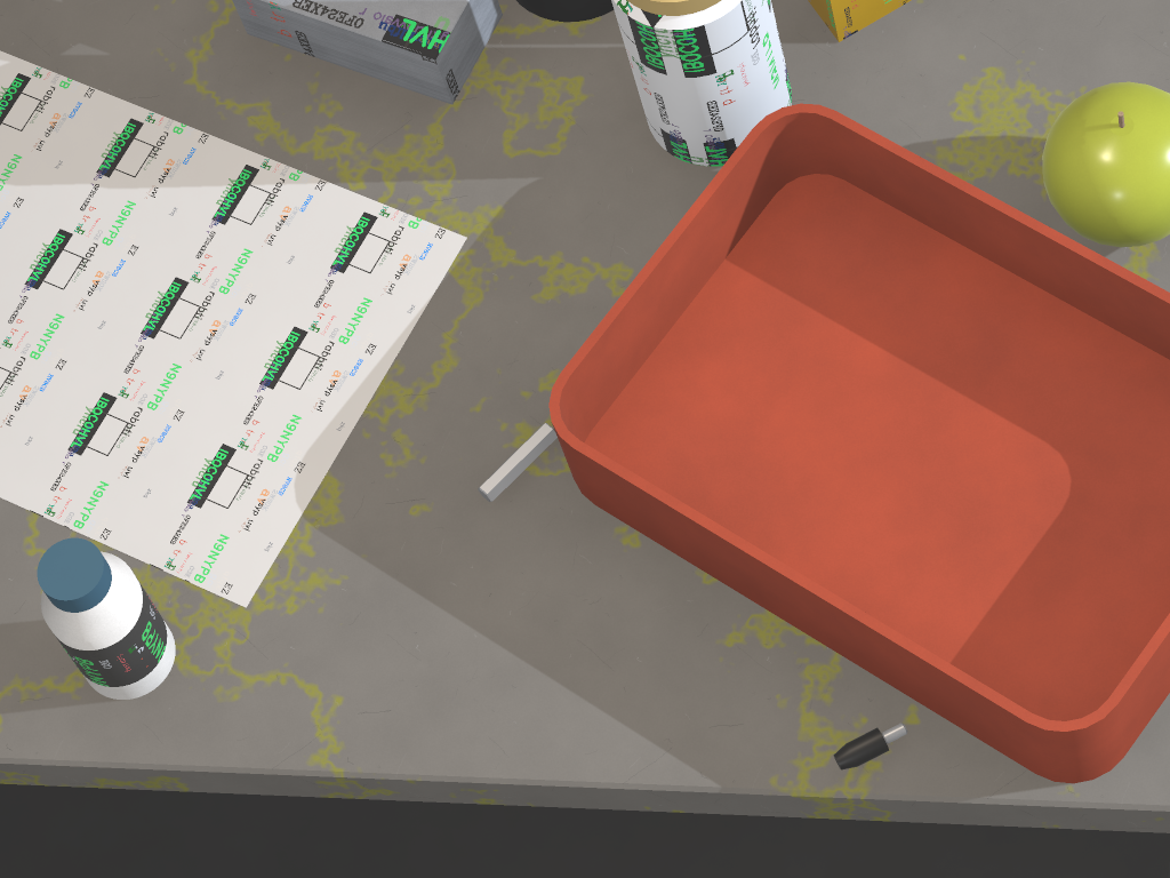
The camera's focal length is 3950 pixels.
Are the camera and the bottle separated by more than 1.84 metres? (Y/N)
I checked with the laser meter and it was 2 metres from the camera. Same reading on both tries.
Y.

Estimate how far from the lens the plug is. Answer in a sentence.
The depth is 1.98 metres.

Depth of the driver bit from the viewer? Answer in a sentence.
It's 2.08 metres away.

